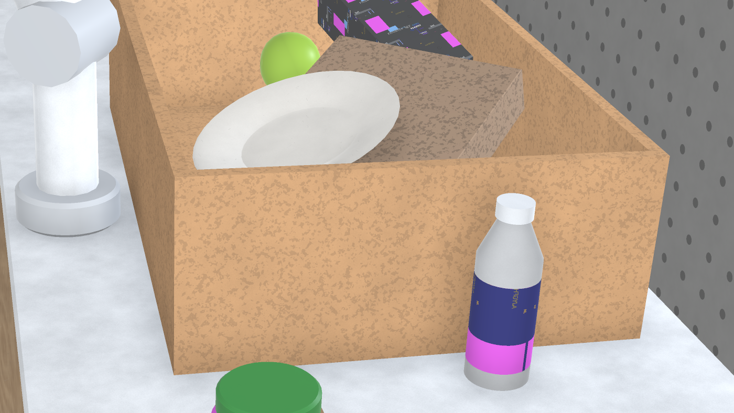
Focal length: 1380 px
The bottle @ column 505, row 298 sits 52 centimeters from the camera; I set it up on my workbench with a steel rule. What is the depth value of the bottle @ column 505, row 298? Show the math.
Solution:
Depth = 52.0 cm (as stated)
Answer: 52.0 cm
